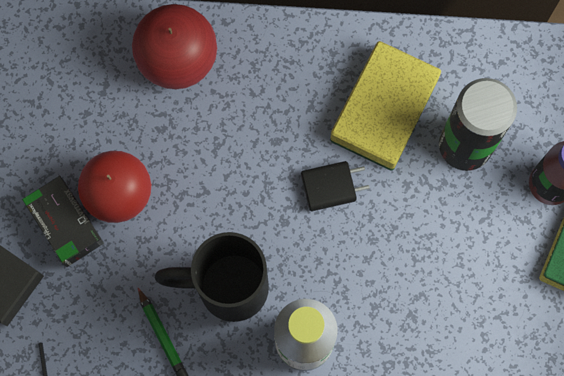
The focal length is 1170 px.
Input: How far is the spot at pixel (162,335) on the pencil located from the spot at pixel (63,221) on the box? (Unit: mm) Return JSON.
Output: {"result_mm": 143}
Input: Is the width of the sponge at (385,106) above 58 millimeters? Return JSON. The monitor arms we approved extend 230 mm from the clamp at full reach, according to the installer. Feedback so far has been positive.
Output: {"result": true}
